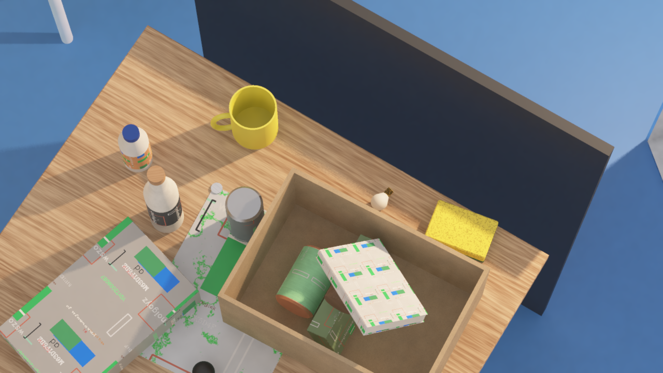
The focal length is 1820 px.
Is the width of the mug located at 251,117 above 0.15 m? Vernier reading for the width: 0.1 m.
nope

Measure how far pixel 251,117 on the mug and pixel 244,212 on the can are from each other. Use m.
0.25 m

